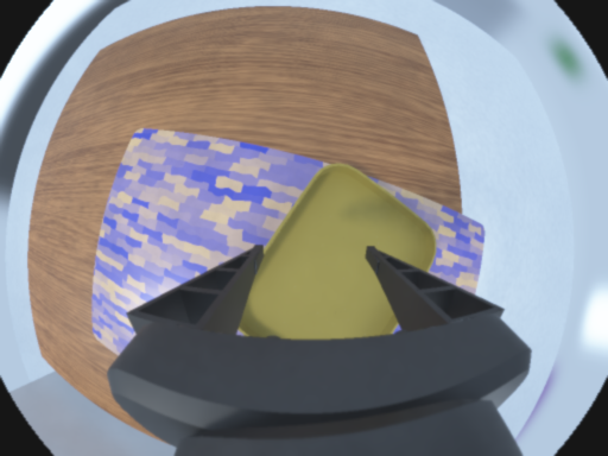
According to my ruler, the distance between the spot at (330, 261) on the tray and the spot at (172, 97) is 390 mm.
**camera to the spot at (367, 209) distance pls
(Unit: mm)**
275

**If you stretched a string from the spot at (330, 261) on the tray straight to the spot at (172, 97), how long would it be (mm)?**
390

